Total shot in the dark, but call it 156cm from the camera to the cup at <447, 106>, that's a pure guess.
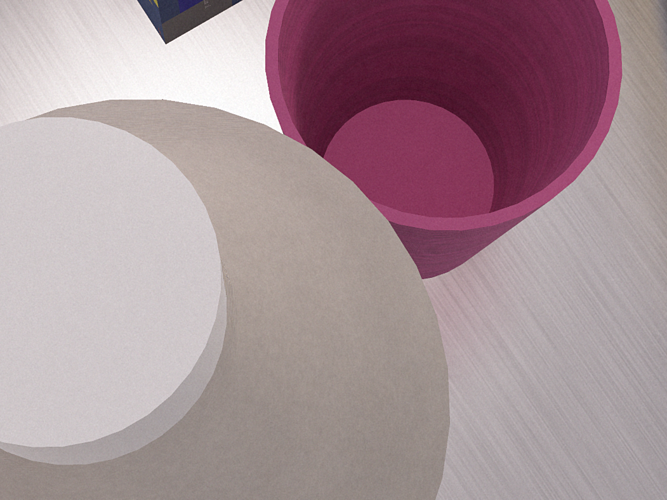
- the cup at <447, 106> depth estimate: 46cm
